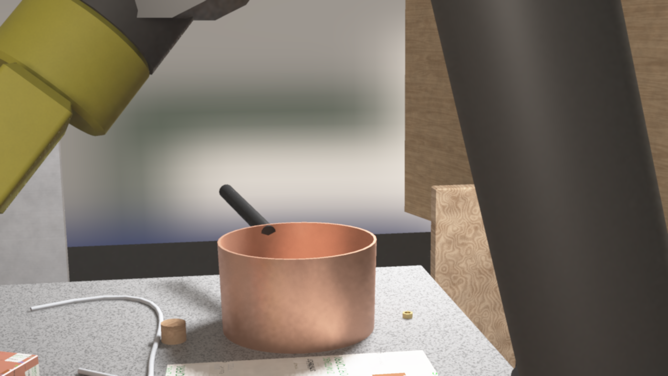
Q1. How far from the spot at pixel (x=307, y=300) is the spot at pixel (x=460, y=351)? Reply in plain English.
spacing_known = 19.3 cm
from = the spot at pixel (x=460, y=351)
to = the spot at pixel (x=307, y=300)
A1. It comes to 19.3 cm.

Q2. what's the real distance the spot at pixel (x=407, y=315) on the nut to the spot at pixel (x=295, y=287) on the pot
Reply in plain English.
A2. Straight line: 20.4 cm.

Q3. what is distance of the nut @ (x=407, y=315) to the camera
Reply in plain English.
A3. Depth: 115.1 cm.

